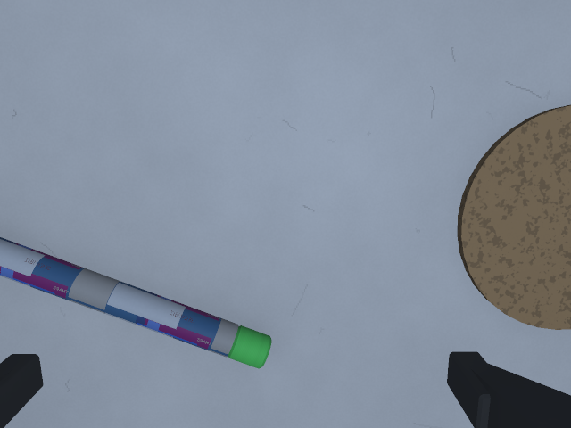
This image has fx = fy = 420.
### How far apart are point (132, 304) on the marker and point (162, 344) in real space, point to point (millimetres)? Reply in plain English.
Around 27 mm.

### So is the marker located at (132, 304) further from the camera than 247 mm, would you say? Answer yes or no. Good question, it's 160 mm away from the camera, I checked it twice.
no

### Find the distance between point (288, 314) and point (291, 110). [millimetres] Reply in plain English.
I get 84 mm.

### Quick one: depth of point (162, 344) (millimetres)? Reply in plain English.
It's 177 mm away.

